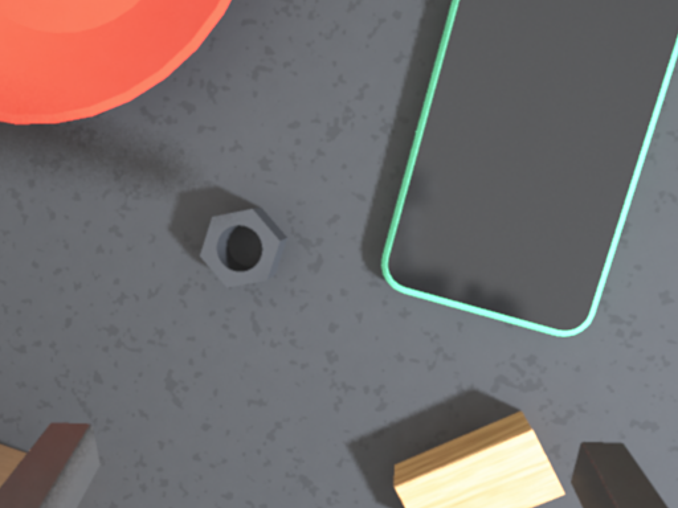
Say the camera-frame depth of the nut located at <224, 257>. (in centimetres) 19.8 centimeters.
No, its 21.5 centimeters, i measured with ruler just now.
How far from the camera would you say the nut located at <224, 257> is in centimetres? 21.5 centimeters.
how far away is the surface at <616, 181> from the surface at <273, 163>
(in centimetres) 12.8 centimeters.
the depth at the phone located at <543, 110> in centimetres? 19.6 centimeters.
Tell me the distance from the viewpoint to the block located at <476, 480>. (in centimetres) 20.6 centimeters.
